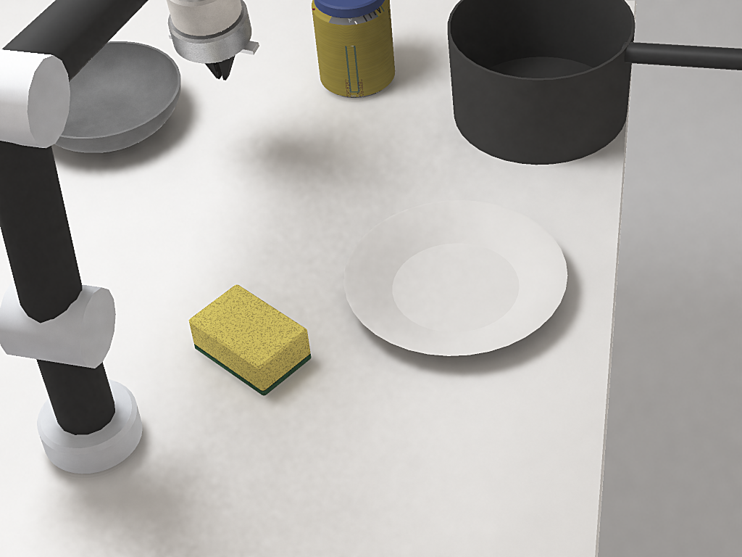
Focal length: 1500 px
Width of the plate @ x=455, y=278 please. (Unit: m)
The width across the plate @ x=455, y=278 works out to 0.22 m.
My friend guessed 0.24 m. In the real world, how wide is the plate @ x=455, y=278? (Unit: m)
The physical width of the plate @ x=455, y=278 comes out to 0.22 m.
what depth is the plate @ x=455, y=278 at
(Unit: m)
The camera sees the plate @ x=455, y=278 at a depth of 1.49 m.
